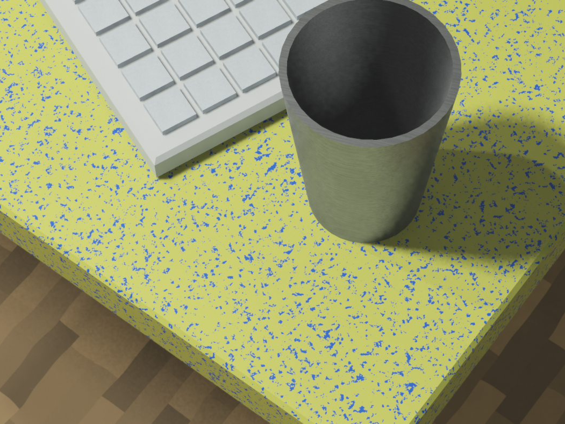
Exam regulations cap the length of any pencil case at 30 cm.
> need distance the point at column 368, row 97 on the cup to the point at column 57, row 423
76.1 cm
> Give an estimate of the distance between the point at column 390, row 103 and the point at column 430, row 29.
5.8 cm
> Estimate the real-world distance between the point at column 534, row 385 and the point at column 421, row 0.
69.6 cm
